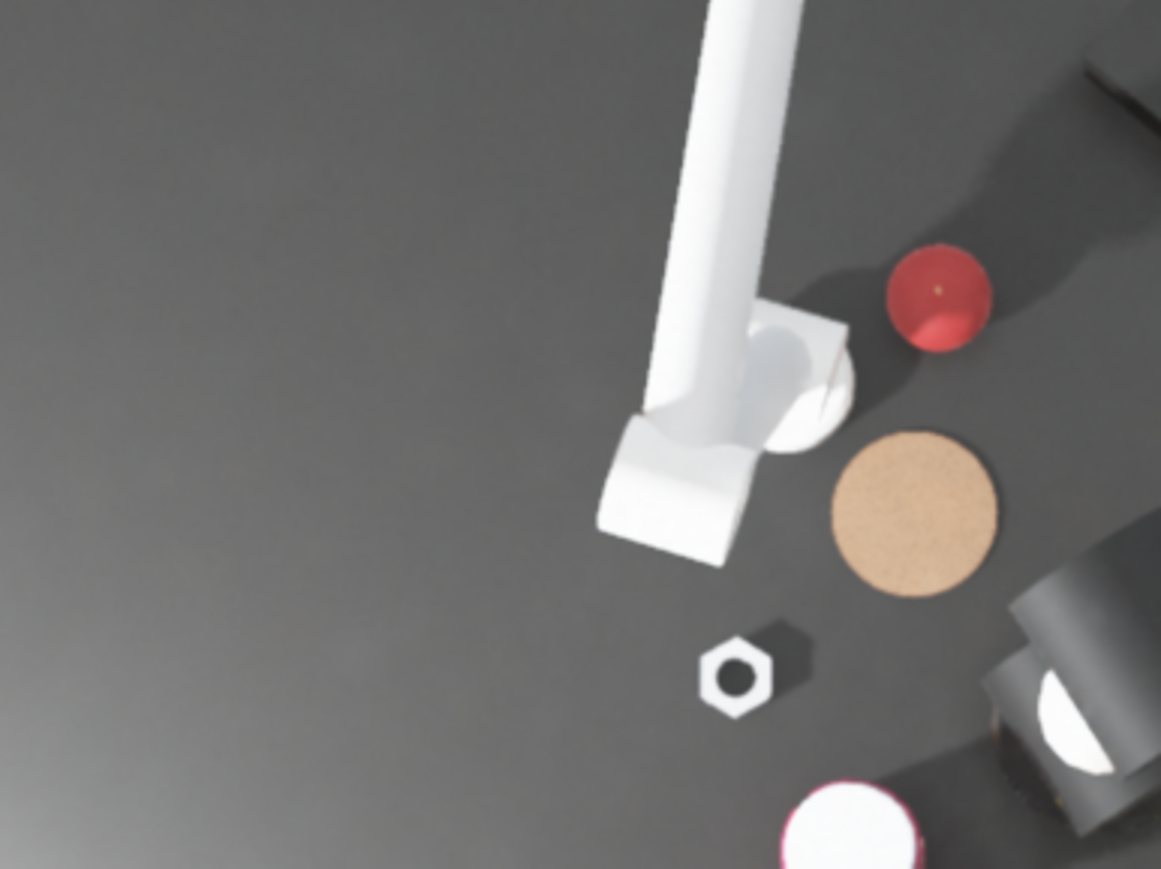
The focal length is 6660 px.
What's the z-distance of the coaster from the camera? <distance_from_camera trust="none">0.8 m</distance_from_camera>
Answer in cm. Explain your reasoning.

Actual size ≈ 9.2 cm
Edge pixels: (834, 514), (994, 514)
Size in the image = 994 - 834 = 160 px
Distance from the camera = focal length * actual size / size in the image = 6660 * 9.2 / 160 = 382.9 cm
